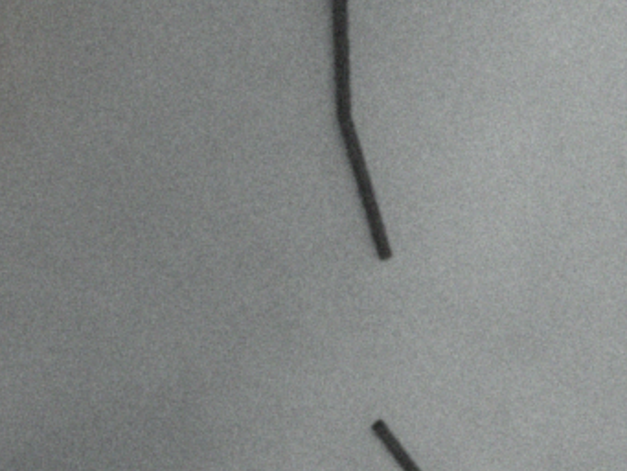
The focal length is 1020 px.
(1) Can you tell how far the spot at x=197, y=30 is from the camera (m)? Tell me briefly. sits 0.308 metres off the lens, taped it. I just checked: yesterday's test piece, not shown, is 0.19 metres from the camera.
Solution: From what you told me, 0.308 metres.
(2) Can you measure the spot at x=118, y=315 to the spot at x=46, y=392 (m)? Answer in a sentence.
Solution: It comes to 0.035 metres.
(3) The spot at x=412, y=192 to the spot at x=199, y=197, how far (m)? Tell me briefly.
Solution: Straight line: 0.067 metres.
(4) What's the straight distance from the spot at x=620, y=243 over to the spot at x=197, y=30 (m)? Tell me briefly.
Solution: Straight line: 0.155 metres.
